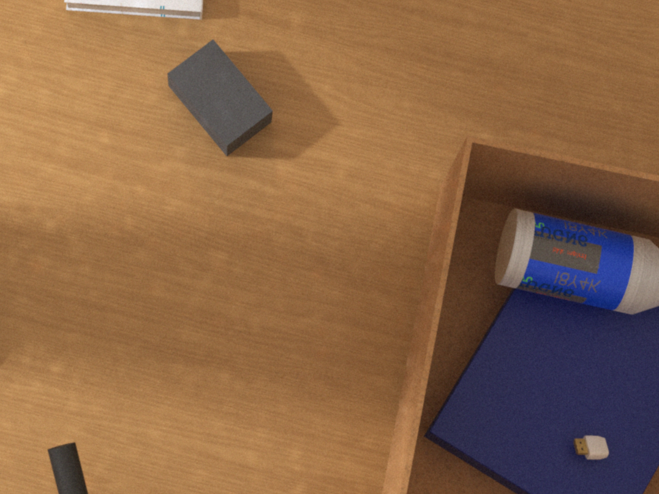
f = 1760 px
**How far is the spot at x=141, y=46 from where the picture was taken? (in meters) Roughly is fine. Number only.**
1.6

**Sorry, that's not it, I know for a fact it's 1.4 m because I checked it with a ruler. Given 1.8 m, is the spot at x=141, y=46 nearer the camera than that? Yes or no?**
Yes

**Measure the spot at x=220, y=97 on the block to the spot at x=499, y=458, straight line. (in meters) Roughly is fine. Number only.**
0.3

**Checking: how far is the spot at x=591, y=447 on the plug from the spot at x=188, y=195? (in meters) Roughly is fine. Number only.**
0.4

